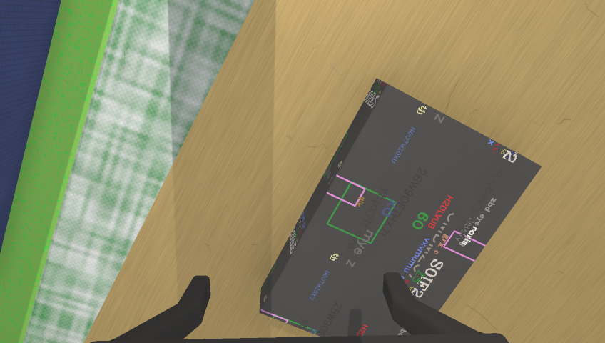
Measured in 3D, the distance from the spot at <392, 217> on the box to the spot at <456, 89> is 7.8 centimetres.
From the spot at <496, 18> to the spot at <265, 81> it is 12.5 centimetres.
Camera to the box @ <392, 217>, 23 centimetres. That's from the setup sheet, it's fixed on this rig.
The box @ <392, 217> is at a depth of 23 centimetres.
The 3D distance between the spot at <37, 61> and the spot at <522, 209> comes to 91.7 centimetres.
